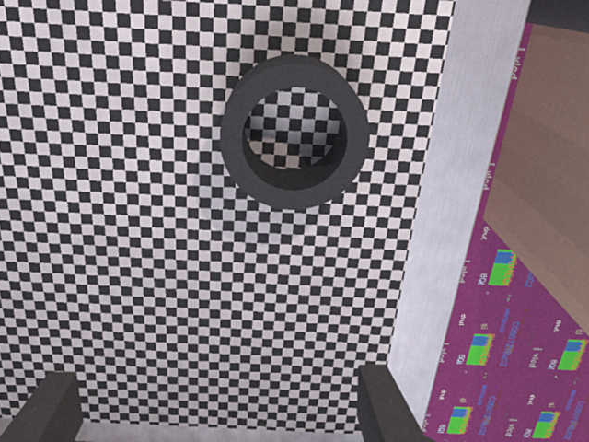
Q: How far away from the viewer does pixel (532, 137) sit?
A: around 42.3 inches
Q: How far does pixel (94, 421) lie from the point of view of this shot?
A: around 21.6 inches
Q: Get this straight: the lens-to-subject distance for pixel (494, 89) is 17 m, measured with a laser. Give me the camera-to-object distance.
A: 17 m can't be right. It looks like about 16.9 inches.
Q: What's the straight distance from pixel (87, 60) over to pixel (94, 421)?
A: around 14.5 inches
